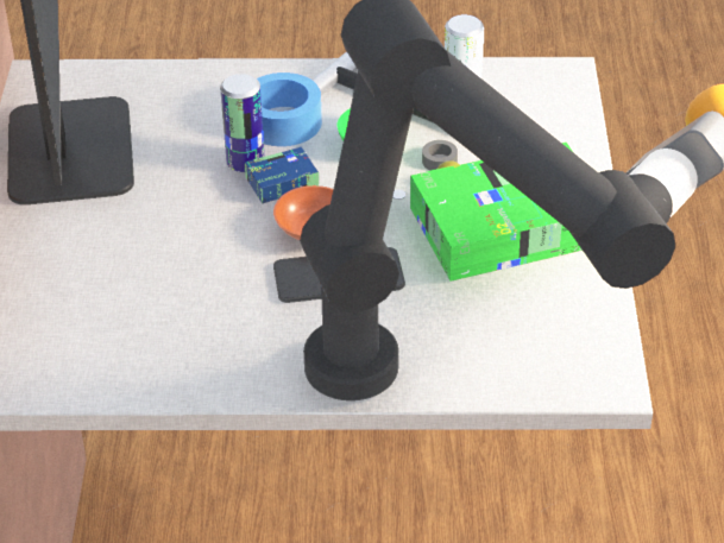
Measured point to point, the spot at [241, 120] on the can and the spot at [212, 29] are 2 metres apart.
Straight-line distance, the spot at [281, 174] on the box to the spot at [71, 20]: 2.1 metres.
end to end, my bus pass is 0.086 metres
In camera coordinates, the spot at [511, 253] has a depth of 2.1 metres.
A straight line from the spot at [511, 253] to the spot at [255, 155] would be 0.4 metres long.
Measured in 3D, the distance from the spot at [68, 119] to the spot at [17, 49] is 1.8 metres.
